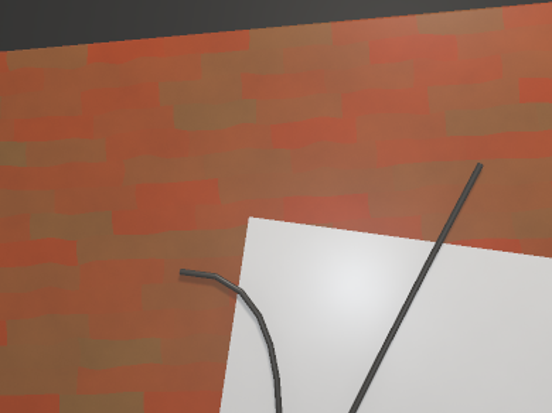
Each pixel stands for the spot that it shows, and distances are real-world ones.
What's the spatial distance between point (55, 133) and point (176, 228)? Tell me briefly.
roughly 12 cm
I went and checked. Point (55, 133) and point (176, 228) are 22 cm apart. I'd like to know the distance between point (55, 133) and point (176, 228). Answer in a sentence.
It comes to 22 cm.
